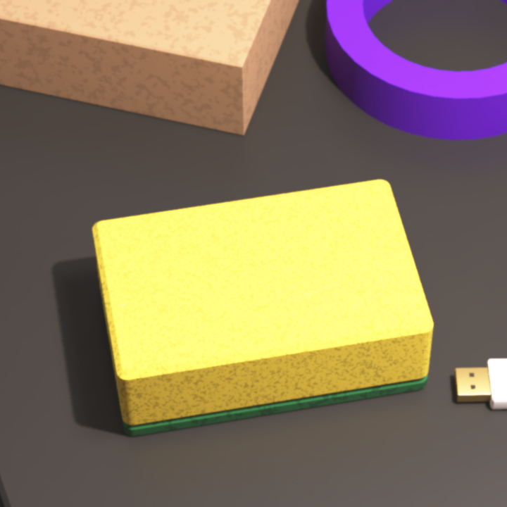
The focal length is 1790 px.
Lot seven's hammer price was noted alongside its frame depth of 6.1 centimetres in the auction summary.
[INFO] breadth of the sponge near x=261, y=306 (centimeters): 7.9
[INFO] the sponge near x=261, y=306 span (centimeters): 11.1
